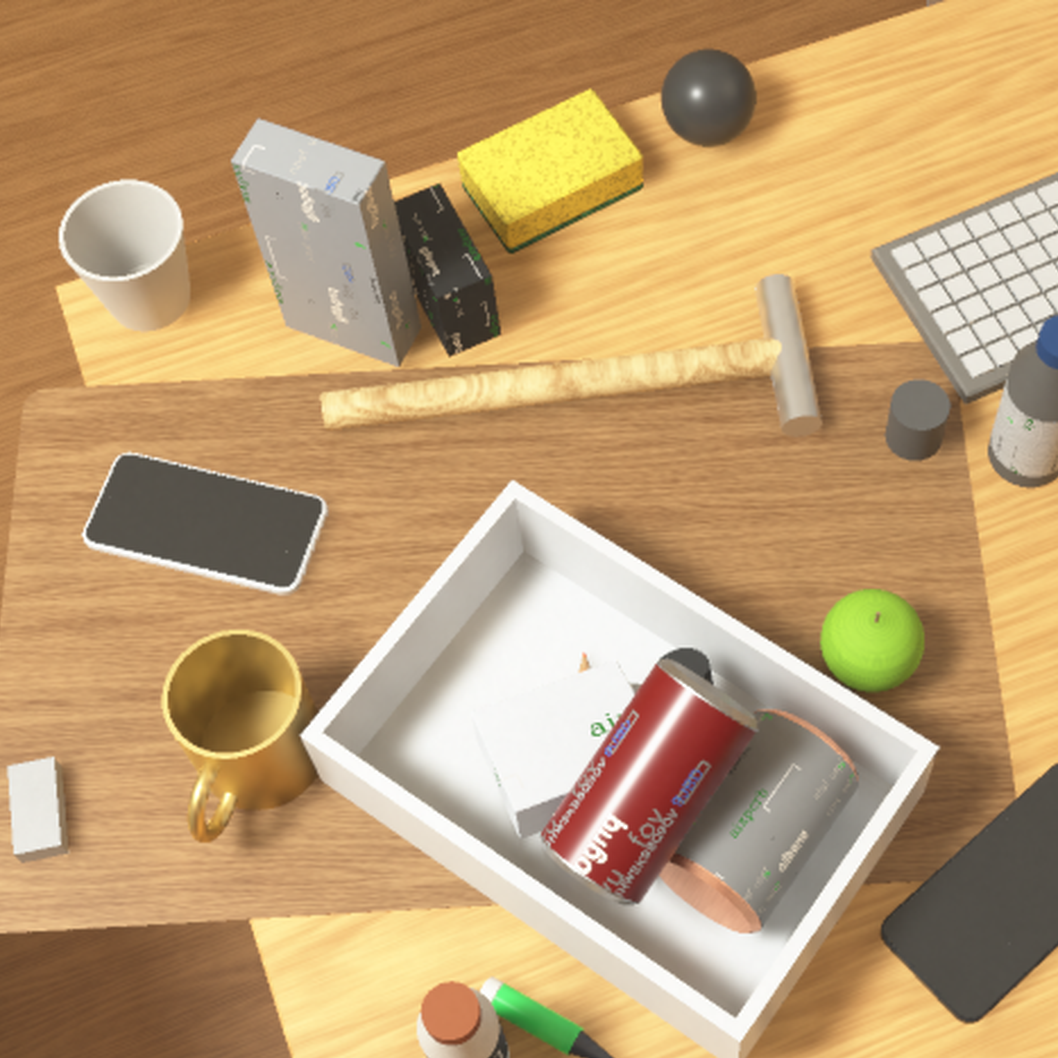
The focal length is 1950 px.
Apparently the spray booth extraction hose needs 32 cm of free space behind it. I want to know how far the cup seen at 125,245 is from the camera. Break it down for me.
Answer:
Physical size ≈ 9.5 cm
Edges: (89, 193), (184, 308)
Size in pixels = sqrt((184 - 89)^2 + (308 - 193)^2) = 149 px
Distance from the camera = focal length * physical size / size in pixels = 1950 * 9.5 / 149 = 124.3 cm
